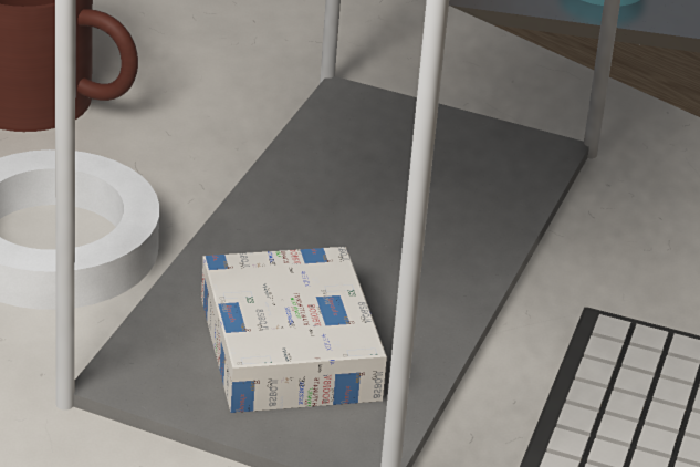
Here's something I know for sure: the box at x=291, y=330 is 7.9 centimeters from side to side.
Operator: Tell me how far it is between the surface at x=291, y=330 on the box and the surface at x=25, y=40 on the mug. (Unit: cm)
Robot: 27.1
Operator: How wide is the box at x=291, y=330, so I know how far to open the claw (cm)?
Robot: 7.9
